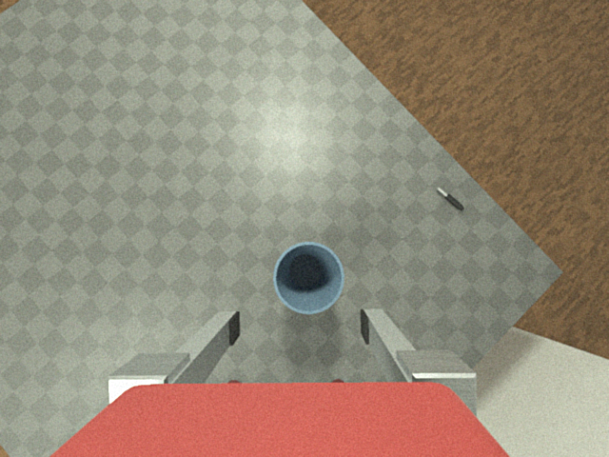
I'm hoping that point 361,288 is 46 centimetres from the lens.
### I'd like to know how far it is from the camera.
36.3 centimetres

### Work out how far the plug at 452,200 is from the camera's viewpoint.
37.2 centimetres

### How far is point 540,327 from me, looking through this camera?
102 centimetres

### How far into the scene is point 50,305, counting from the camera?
34.5 centimetres

